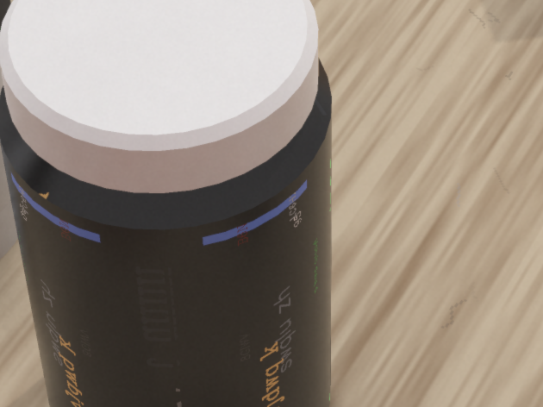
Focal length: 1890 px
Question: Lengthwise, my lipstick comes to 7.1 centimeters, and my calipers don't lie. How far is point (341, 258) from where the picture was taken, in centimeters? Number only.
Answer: 46.5

